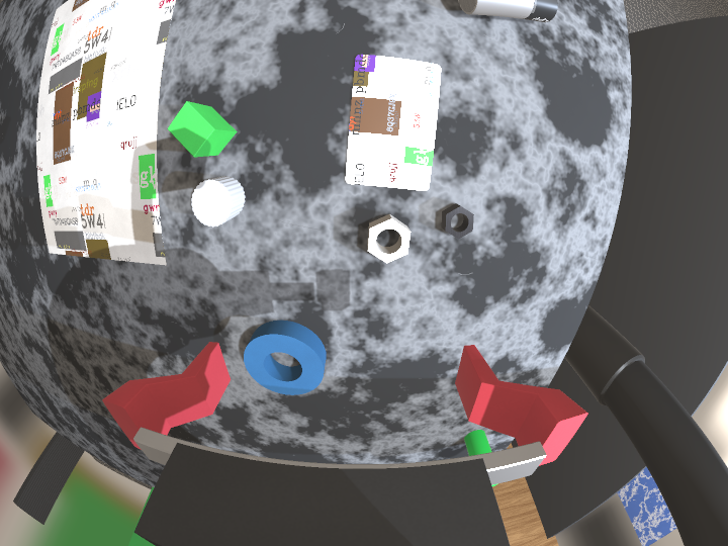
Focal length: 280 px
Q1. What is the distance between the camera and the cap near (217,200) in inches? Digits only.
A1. 6.1

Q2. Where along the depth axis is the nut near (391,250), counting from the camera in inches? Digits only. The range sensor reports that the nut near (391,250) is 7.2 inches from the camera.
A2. 7.2

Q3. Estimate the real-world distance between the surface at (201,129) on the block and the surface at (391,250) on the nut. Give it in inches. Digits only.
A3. 5.5

